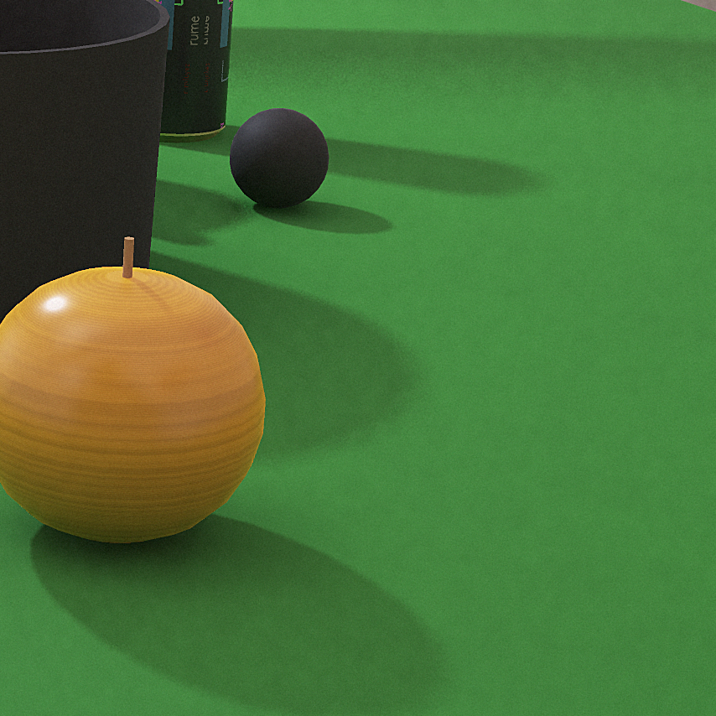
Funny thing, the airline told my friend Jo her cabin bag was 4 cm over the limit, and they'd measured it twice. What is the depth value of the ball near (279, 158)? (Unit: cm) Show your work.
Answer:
Real size ≈ 3.9 cm
Opposite edges: (230, 158), (328, 158)
Size in the image = 328 − 230 = 98 px
Focal length ≈ 2280 px
Depth = focal length × real size ÷ size in the image = 2280 × 3.9 ÷ 98 = 90.7 cm
